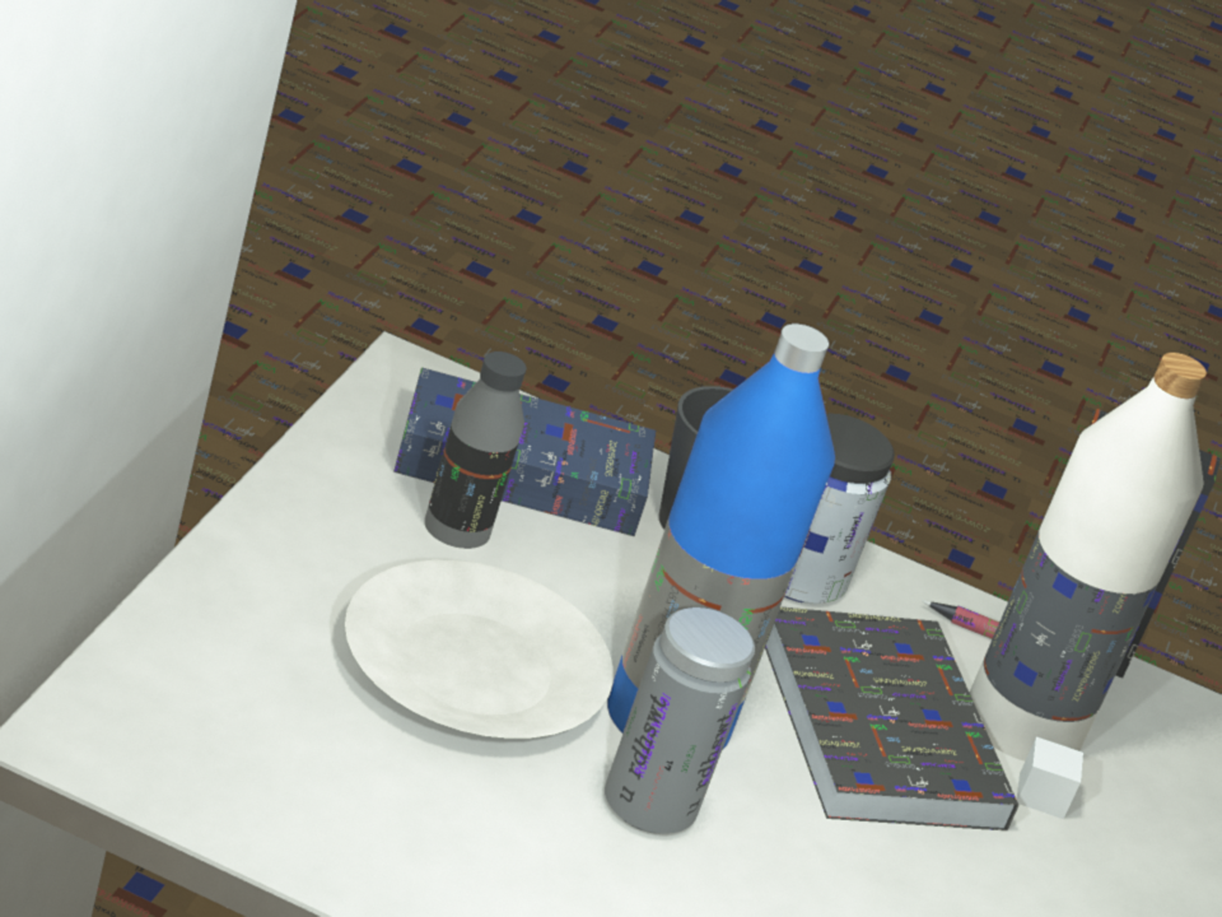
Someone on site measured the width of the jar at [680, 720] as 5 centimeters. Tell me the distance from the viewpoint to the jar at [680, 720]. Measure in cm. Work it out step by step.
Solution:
Real span = 5.0 cm (your figure)
Endpoints: (634, 704), (726, 738)
Apparent span = √((726 − 634)² + (738 − 704)²) = 98 px
Focal length ≈ 2830 px
Depth = focal length × real span ÷ apparent span = 2830 × 5.0 ÷ 98 = 144.4 cm
